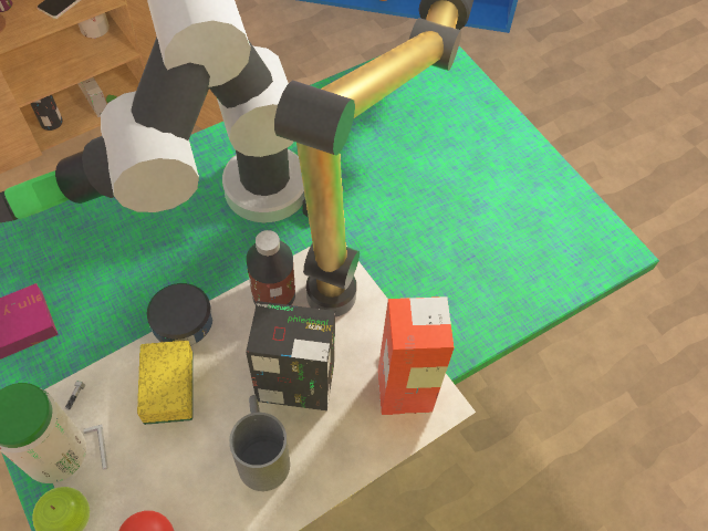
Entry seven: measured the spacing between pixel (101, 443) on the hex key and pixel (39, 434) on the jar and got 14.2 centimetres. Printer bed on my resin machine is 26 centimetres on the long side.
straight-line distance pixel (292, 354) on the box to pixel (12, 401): 31.1 centimetres.
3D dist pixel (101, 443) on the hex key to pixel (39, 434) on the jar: 14.2 centimetres.
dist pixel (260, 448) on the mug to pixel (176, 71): 47 centimetres.
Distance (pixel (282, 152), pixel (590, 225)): 48 centimetres.
